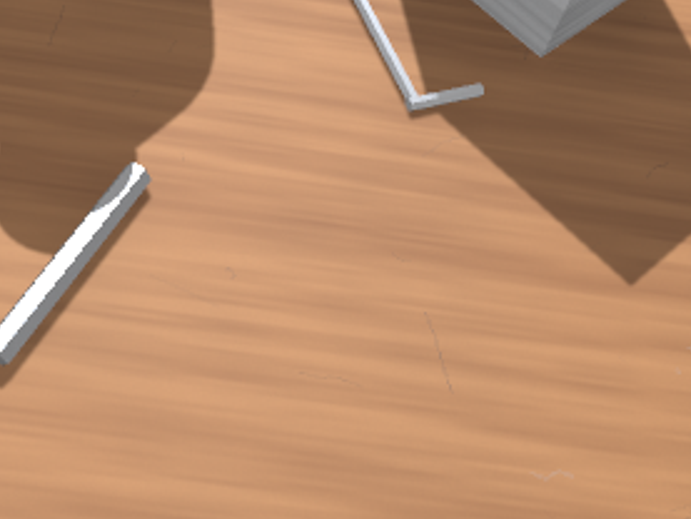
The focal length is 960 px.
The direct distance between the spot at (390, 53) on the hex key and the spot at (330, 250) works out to 6.6 centimeters.
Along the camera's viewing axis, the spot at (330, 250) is 23.7 centimeters out.
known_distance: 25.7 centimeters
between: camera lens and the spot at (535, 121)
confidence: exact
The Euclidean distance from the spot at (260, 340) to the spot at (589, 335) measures 7.6 centimeters.
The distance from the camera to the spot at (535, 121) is 25.7 centimeters.
